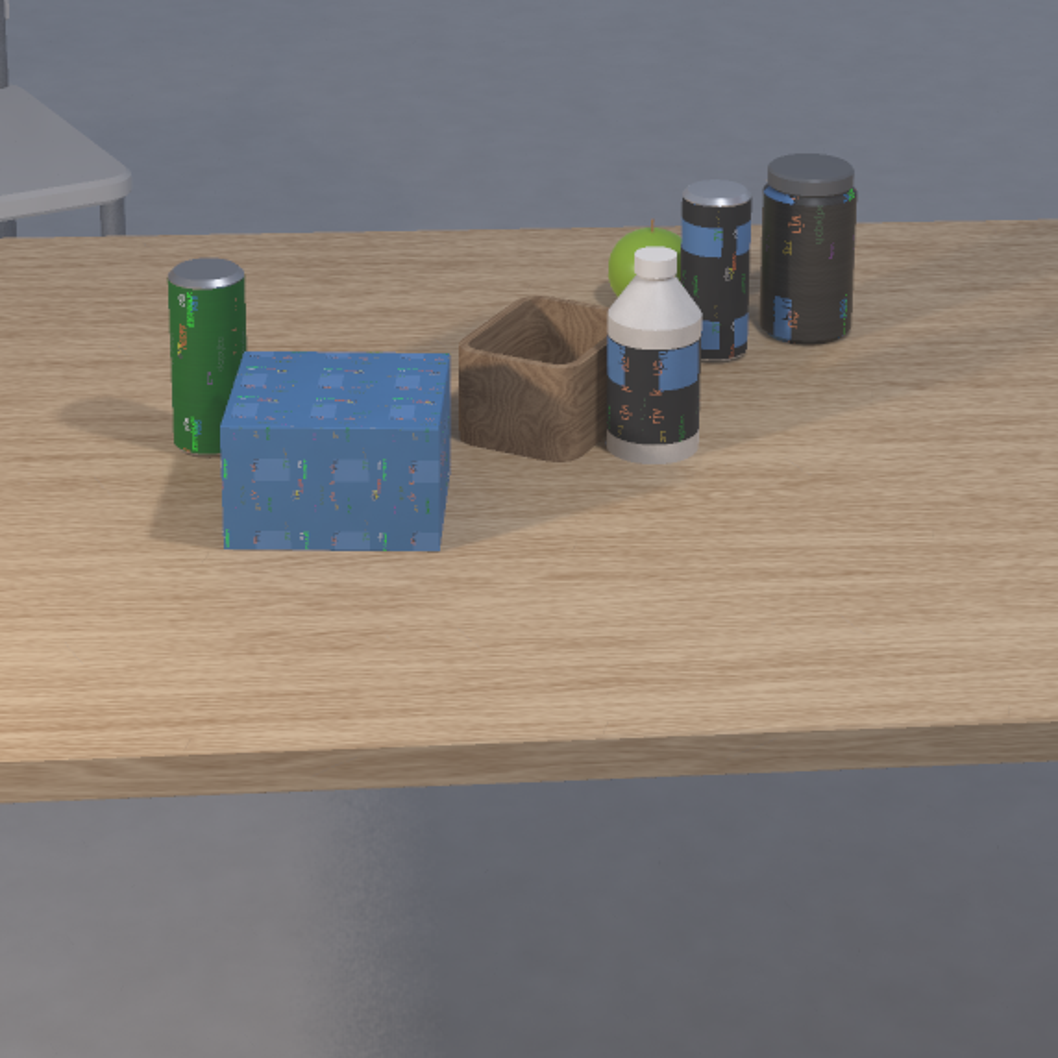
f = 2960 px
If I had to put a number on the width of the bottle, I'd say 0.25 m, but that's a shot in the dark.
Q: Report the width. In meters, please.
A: 0.07
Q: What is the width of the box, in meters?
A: 0.15
